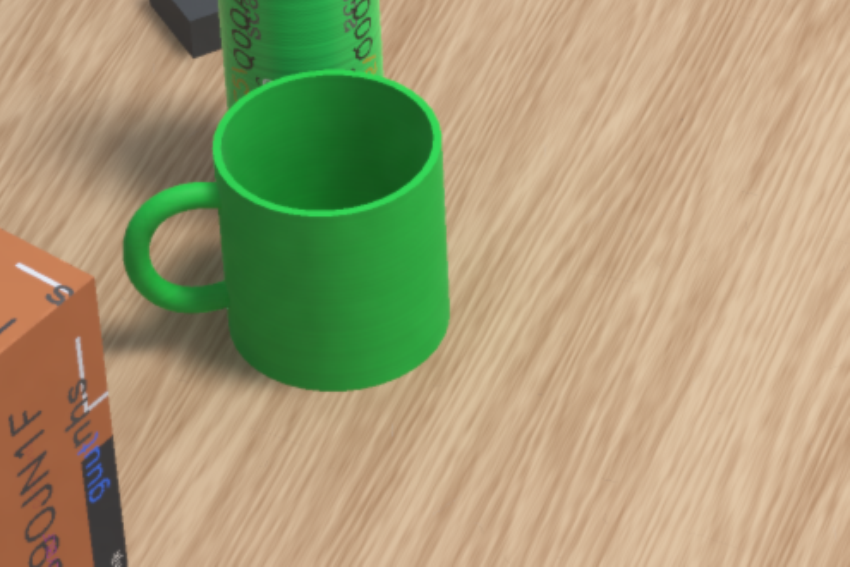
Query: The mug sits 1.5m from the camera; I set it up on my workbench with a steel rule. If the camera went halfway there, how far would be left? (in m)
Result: 0.75
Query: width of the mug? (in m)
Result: 0.11
